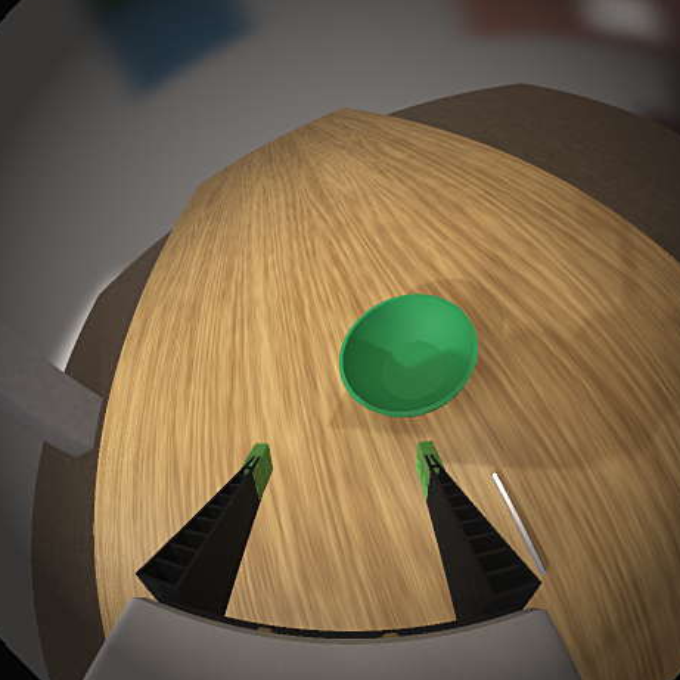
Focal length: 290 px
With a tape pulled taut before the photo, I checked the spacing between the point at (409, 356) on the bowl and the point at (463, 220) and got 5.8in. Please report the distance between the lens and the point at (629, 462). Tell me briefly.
Measured from the camera, the point at (629, 462) is 3.4in away.

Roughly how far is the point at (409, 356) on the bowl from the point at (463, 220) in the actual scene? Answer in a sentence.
A string stretched from the point at (409, 356) on the bowl to the point at (463, 220) would measure 5.8in.

